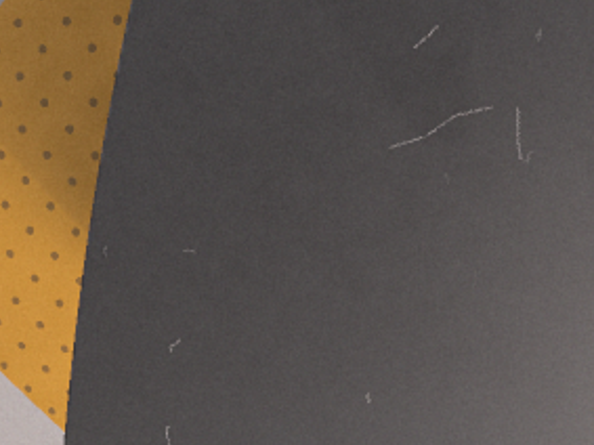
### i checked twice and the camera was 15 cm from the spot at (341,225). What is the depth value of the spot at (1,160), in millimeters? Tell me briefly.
The z-distance from the camera to the spot at (1,160) is 241 millimeters.

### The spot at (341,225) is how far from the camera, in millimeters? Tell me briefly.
The spot at (341,225) has a depth from the camera of 150 millimeters.

